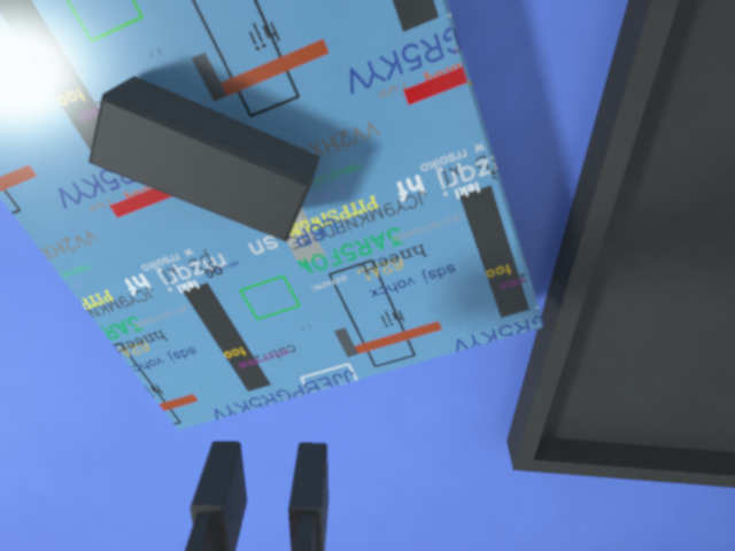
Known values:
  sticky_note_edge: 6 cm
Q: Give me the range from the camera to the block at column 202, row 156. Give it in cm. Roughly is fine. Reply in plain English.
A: Approximately 15 cm.
